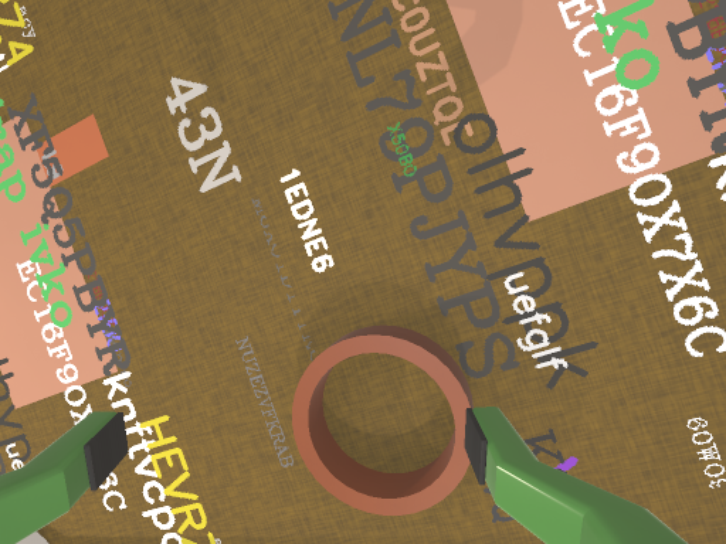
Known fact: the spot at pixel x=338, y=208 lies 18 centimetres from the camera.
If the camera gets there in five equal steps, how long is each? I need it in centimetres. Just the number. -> 3.6
